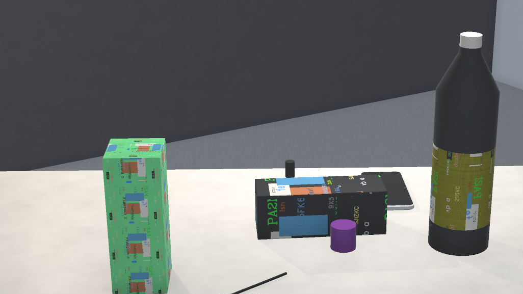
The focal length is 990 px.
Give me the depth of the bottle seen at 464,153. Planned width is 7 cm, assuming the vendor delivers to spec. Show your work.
Real size: about 8.6 cm
Edges: (433, 141), (495, 146)
Size in pixels = sqrt((495 - 433)^2 + (146 - 141)^2) = 62 px
Distance = focal length * real size / size in pixels = 990 * 8.6 / 62 = 137.3 cm
